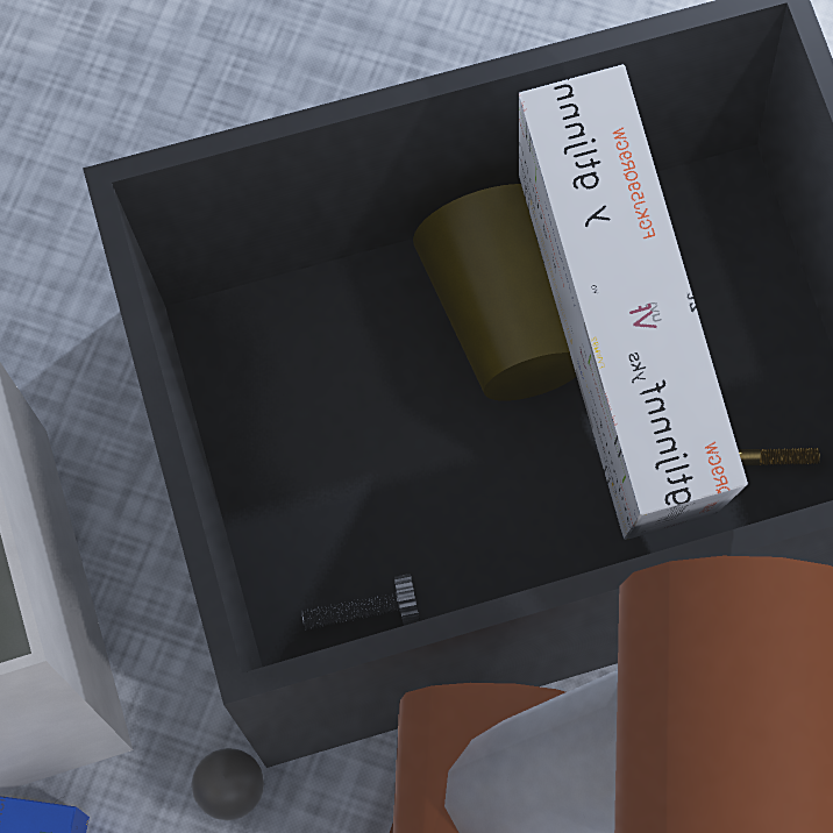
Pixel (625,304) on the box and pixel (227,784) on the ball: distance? Roughly 347 mm.
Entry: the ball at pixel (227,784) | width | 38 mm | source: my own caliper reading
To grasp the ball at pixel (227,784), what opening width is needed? 38 mm, as you mentioned.
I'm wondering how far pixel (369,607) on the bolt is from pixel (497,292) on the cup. 191 mm
